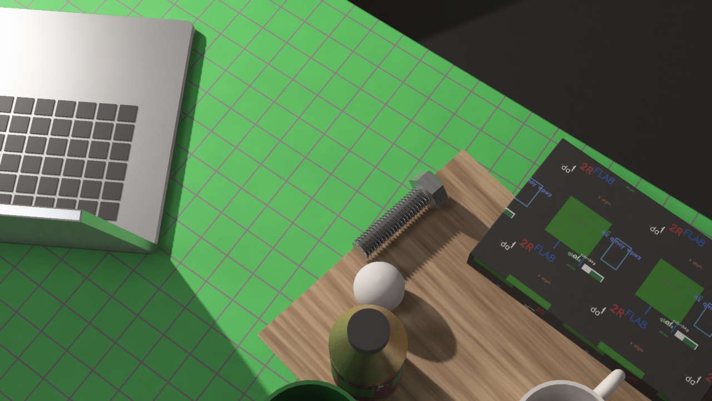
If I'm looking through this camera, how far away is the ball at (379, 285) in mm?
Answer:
767 mm
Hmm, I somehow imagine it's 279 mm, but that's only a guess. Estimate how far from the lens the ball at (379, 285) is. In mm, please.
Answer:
767 mm
